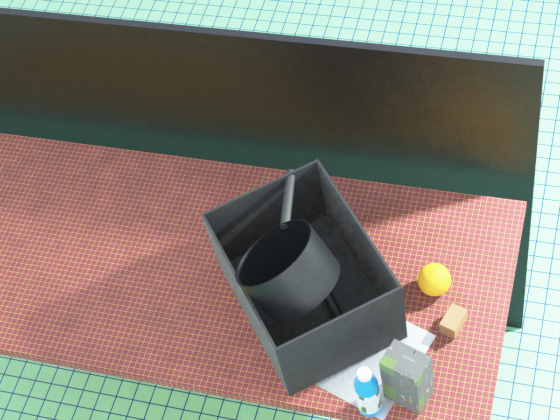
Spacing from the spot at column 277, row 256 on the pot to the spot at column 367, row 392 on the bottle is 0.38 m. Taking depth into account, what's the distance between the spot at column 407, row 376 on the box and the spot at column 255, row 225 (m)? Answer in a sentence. It comes to 0.57 m.
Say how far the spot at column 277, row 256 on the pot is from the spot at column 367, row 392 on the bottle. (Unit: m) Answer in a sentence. That's given as 0.38 m.
